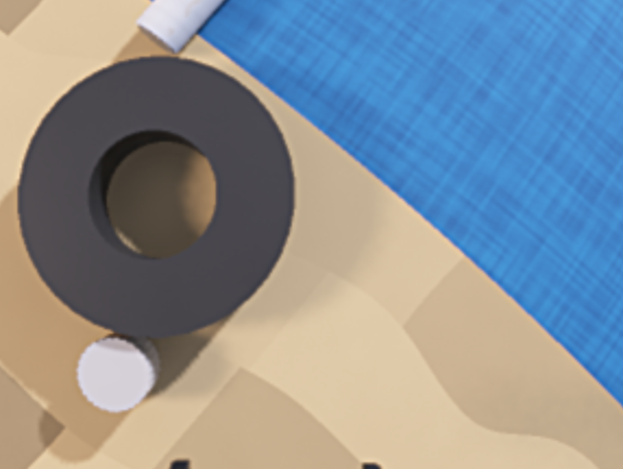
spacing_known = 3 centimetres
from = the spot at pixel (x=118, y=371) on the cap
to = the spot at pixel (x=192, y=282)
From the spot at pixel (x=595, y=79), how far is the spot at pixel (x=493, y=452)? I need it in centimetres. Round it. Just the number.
12
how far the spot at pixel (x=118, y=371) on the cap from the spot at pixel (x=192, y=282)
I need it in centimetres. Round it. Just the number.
3
